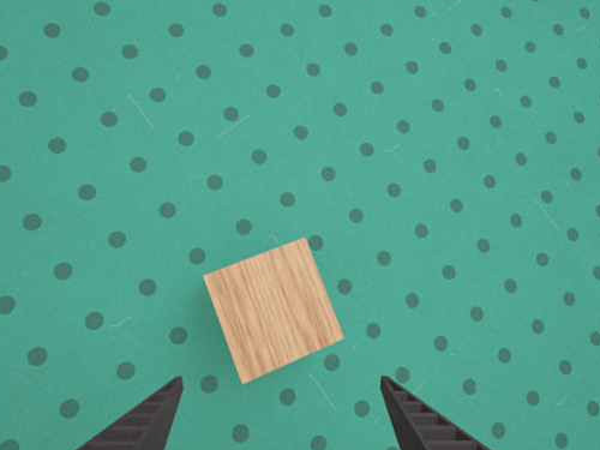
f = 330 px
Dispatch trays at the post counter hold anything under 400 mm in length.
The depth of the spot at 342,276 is 225 mm.
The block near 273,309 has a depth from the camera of 159 mm.
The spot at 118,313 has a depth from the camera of 191 mm.
